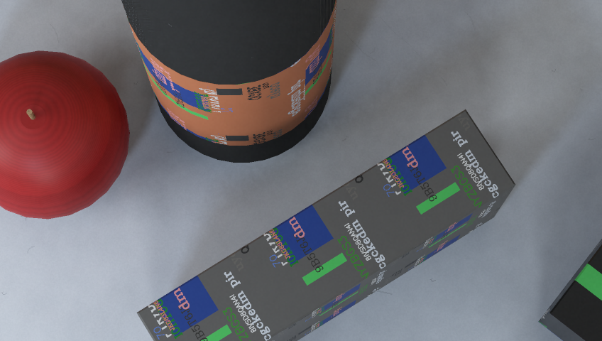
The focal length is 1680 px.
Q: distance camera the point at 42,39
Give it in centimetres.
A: 83.4 cm
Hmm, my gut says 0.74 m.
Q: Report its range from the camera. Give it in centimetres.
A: 83.4 cm
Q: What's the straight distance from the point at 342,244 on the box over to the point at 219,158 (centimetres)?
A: 11.5 cm
